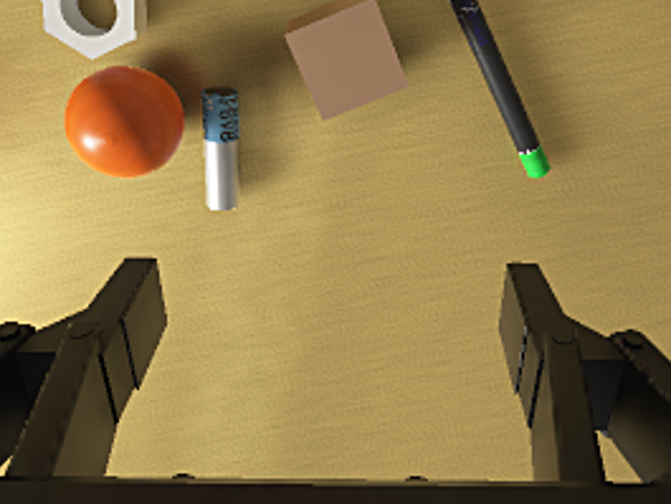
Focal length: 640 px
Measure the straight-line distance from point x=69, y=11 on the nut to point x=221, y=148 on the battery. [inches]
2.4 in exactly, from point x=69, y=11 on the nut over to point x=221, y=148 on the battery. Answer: 2.4 in
